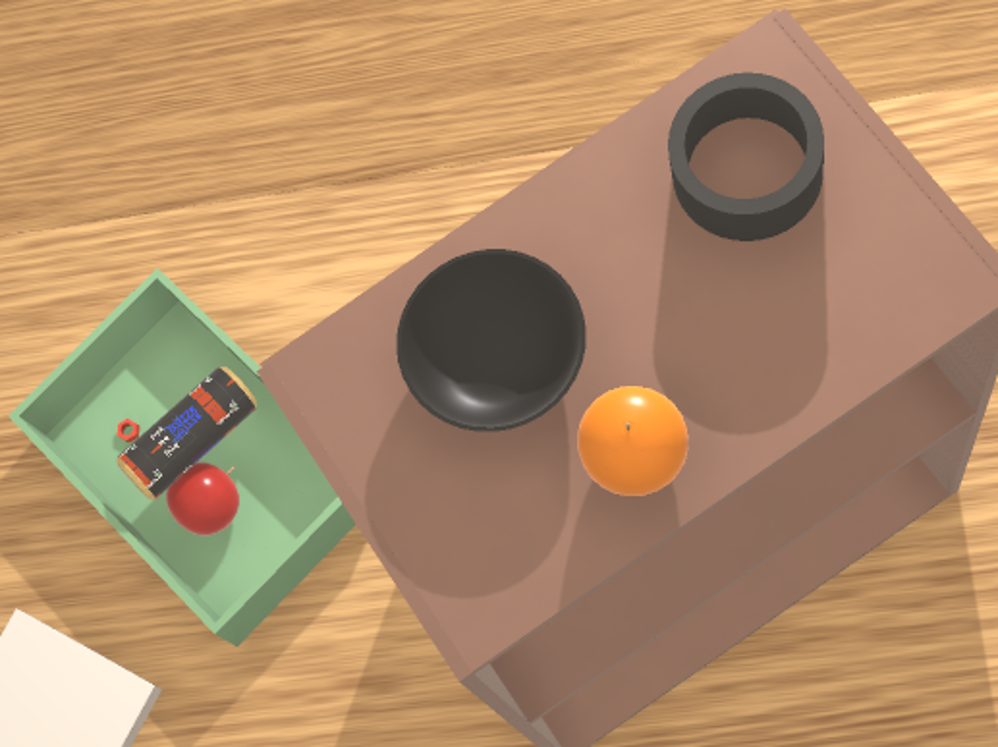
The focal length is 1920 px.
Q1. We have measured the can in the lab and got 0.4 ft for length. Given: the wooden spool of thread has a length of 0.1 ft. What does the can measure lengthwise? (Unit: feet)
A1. 0.4

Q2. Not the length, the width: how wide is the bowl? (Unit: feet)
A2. 0.4

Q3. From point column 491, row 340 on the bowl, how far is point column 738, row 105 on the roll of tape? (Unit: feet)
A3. 0.7

